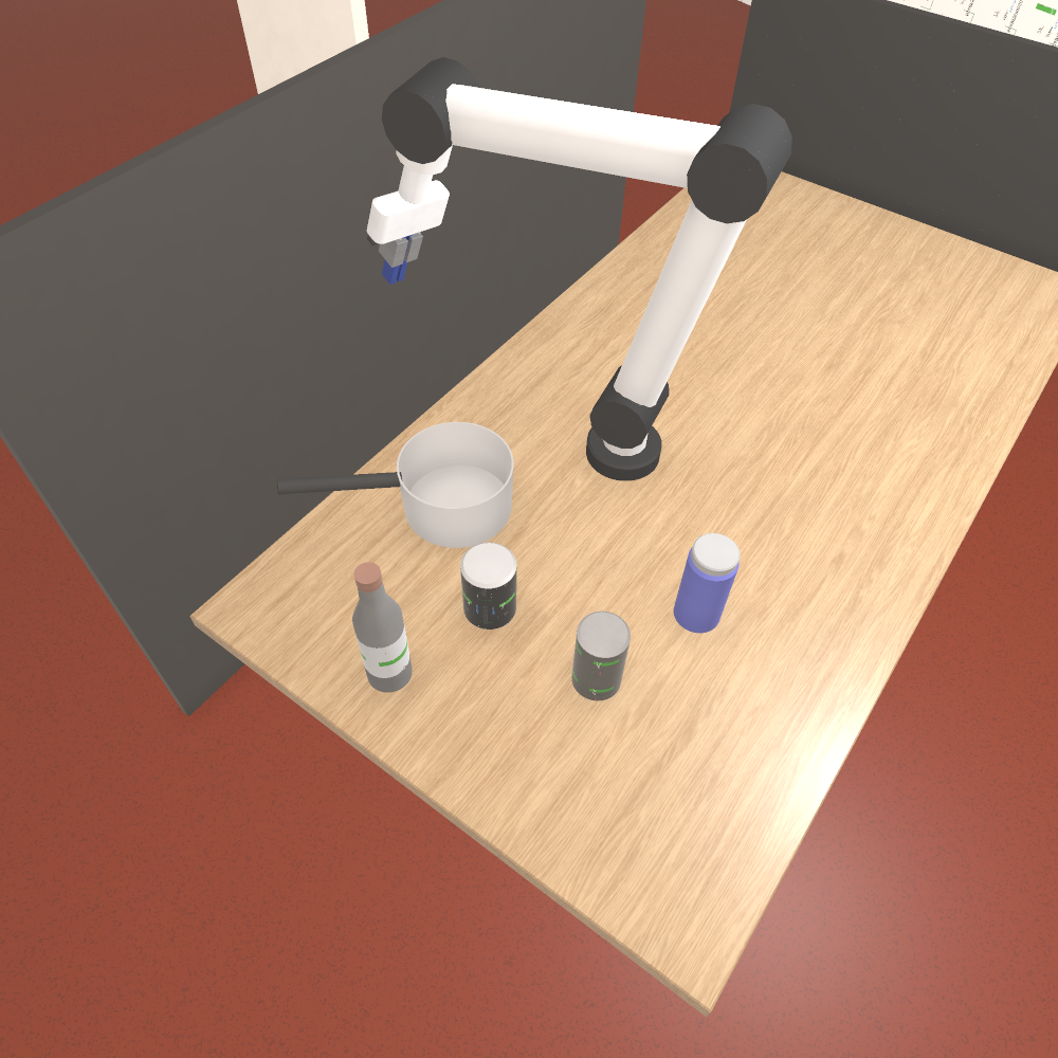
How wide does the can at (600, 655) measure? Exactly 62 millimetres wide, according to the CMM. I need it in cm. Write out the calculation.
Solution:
Physical size ≈ 6.2 cm (your figure)
So the width is 6.2 cm.
